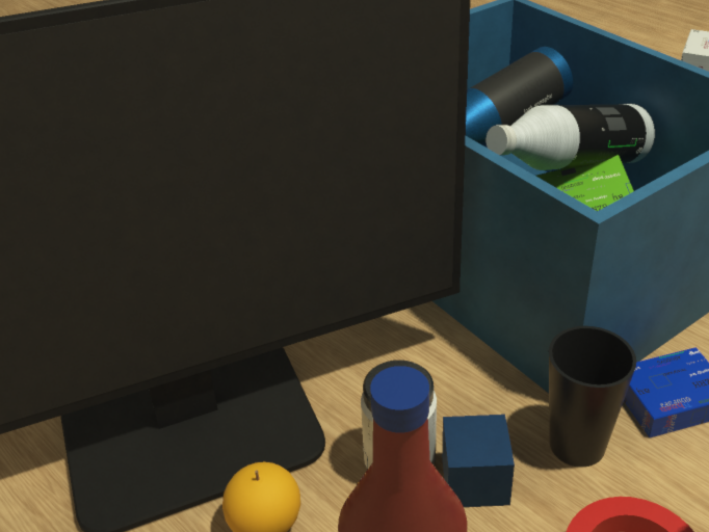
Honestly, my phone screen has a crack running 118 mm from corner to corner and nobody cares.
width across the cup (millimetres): 63
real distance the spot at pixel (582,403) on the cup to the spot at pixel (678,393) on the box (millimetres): 143
